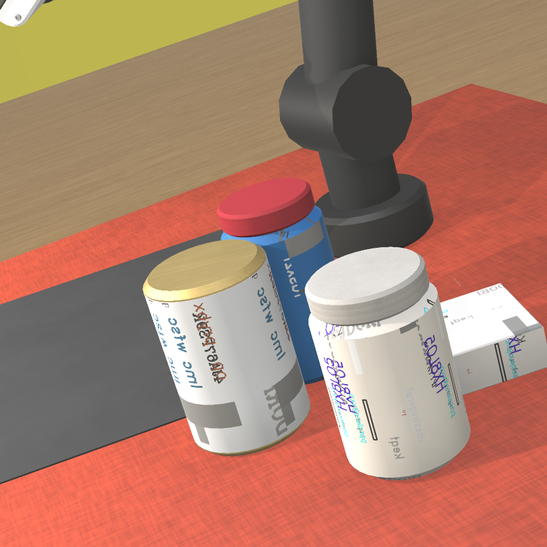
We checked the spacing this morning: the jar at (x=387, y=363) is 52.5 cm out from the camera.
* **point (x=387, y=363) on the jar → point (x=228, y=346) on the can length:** 9.6 cm.
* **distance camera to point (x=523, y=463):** 54.2 cm.
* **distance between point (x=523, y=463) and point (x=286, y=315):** 16 cm.
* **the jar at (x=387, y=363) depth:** 52.5 cm.
